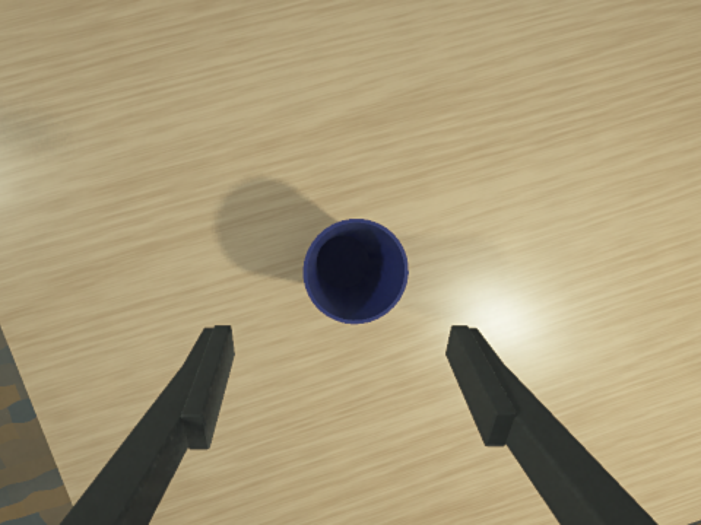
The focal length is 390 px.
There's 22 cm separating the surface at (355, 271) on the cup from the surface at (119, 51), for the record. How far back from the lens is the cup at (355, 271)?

The depth is 28.6 cm.

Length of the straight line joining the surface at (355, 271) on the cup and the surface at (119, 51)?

It's 22 cm.

